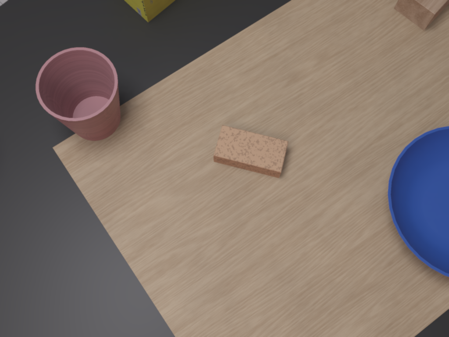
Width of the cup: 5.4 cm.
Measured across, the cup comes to 5.4 cm.
